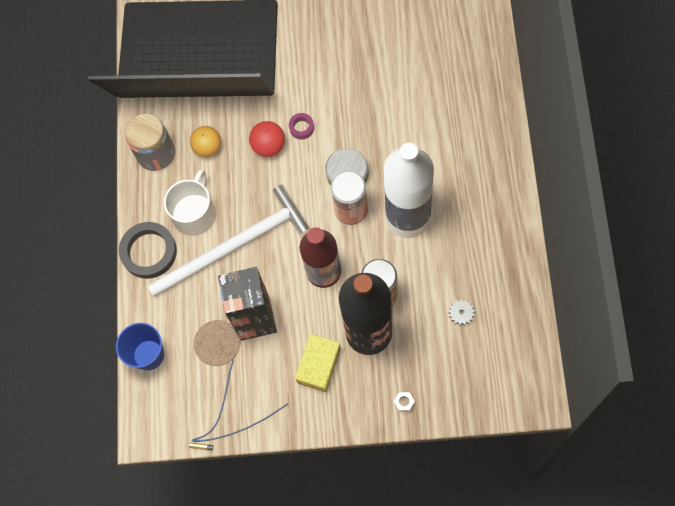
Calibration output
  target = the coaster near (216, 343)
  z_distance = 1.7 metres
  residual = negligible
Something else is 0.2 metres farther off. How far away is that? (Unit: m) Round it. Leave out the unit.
1.9
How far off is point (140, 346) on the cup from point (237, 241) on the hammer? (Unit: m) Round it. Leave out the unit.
0.2
